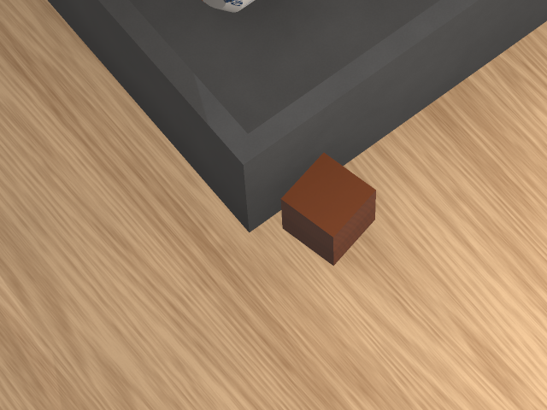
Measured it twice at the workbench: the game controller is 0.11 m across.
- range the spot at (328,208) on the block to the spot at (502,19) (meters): 0.14
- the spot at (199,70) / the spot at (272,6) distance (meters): 0.05
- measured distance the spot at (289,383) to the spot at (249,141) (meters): 0.12
